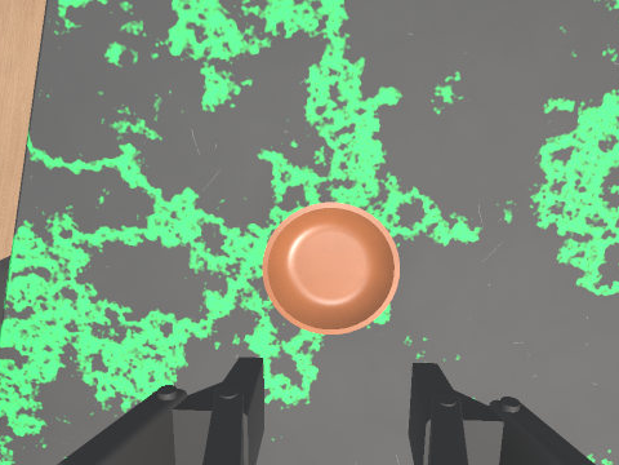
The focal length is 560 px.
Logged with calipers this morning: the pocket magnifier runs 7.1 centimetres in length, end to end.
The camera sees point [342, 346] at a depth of 33 centimetres.
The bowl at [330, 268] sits 31.5 centimetres from the camera.
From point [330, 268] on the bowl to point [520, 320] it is 11.5 centimetres.
